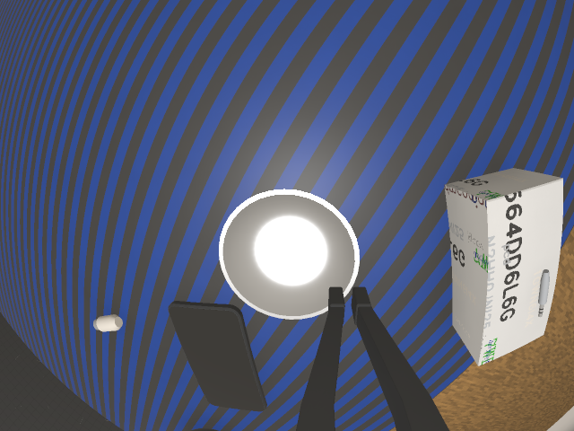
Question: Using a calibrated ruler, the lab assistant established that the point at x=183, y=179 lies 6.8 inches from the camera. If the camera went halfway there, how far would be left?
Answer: That would be 3.4 inches.

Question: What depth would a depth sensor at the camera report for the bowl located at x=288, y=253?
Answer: The camera is separated from the bowl located at x=288, y=253 by 6.8 inches.

